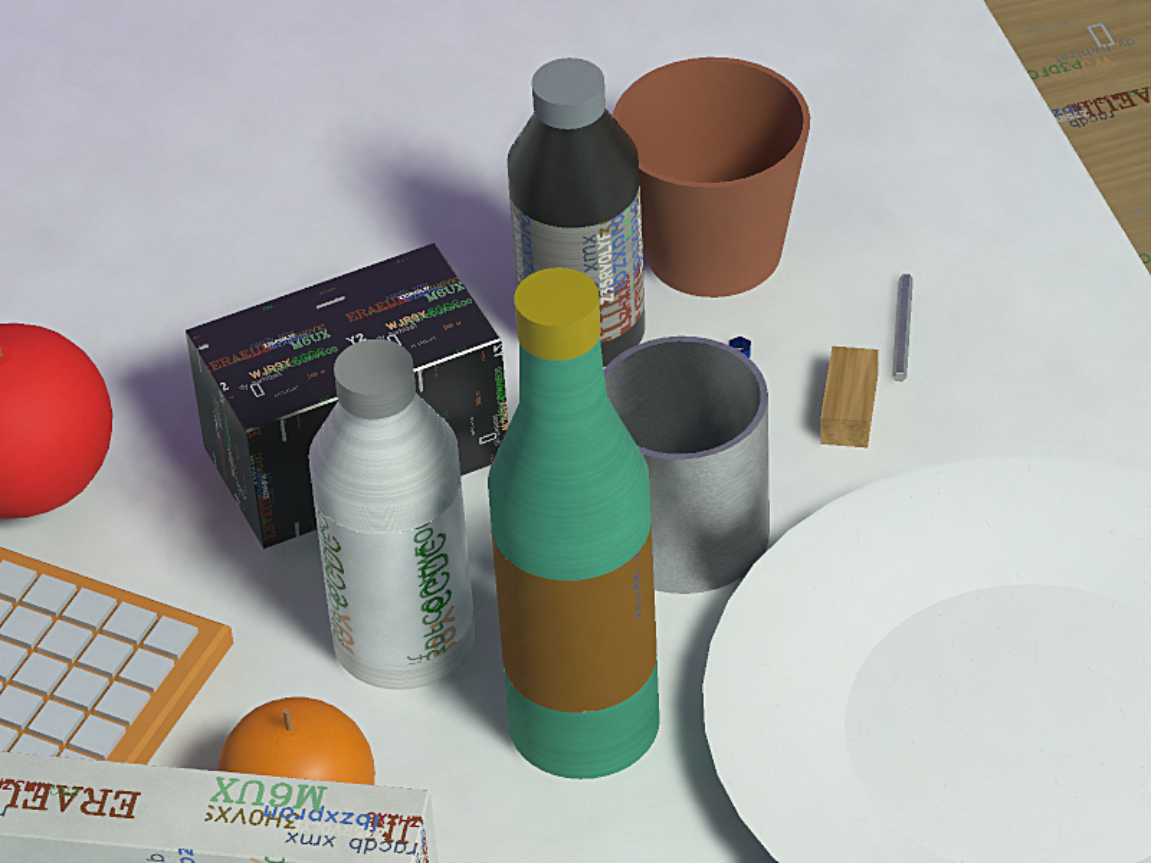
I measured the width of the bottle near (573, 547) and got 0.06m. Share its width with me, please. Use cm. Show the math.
True size ≈ 6.0 cm, as given
So the width is 6.0 cm.
